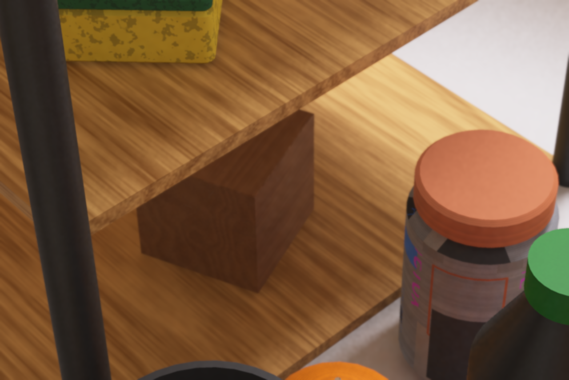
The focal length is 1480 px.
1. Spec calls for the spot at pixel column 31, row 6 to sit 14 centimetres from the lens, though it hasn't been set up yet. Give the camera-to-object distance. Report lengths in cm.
41.3 centimetres.
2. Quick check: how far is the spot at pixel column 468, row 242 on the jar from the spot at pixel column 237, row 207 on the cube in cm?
11.3 centimetres.
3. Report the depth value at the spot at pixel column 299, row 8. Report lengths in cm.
57.7 centimetres.
